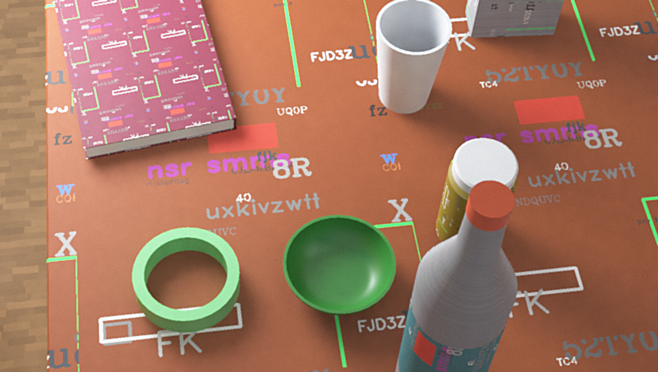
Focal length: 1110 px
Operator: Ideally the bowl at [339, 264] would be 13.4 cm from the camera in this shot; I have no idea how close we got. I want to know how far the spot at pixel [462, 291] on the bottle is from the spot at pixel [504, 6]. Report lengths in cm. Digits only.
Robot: 47.2
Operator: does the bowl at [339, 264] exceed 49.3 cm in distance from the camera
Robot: Yes.
